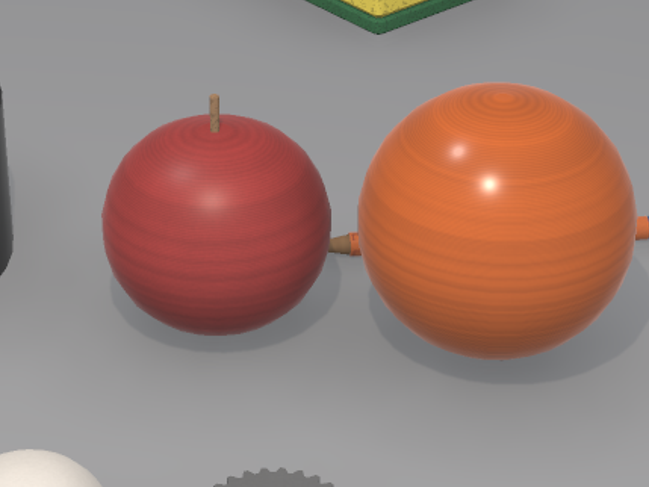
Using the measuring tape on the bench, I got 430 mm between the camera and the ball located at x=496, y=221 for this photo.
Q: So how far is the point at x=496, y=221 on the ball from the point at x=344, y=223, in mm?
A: about 95 mm
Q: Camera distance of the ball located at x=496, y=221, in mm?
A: 430 mm
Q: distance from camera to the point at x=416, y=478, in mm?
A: about 430 mm
